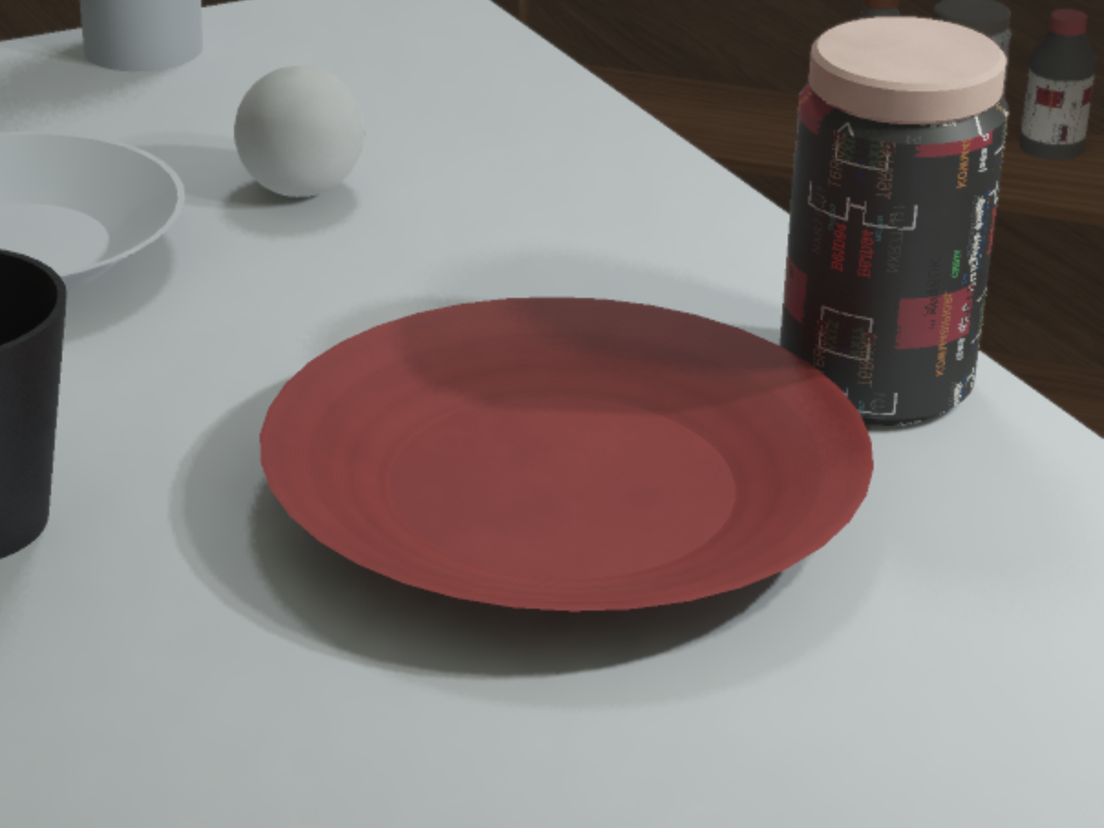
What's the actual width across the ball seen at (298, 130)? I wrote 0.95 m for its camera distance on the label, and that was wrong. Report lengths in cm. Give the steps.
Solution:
Distance from the camera ~ 104.1 cm
Opposite edges: (234, 131), (362, 131)
Span in pixels = 362 - 234 = 128 px
Focal length ~ 2430 px
Physical span = distance from the camera * span in pixels / focal length = 104.1 * 128 / 2430 = 5.5 cm
